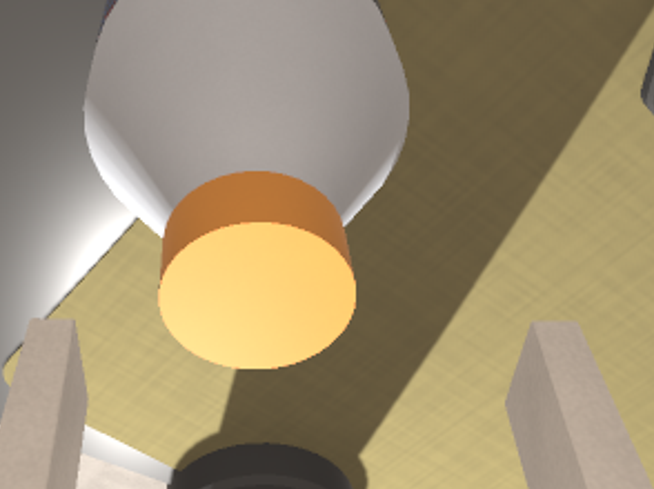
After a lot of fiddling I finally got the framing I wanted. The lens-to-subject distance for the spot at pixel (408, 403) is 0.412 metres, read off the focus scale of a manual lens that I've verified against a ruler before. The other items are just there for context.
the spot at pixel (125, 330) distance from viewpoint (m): 0.369
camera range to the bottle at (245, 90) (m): 0.149
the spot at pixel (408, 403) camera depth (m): 0.412
